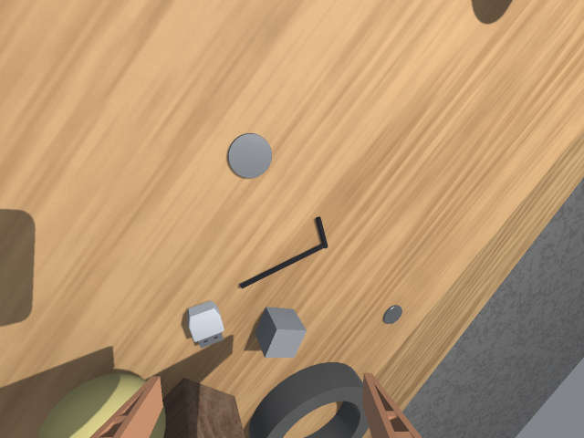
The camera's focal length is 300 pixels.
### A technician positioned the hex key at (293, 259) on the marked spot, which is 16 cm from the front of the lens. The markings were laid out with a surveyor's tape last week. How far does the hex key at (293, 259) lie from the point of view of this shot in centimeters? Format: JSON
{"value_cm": 16}

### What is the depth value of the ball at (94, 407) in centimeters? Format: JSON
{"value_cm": 11.6}

